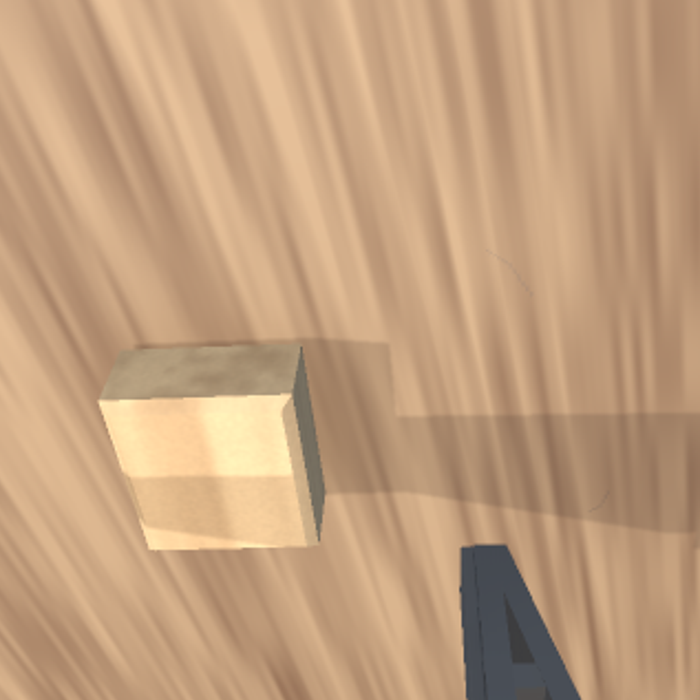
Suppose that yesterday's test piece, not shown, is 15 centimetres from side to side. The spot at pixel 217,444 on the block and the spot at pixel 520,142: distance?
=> 4.7 centimetres
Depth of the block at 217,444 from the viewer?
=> 10.7 centimetres
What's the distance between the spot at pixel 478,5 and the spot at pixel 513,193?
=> 2 centimetres
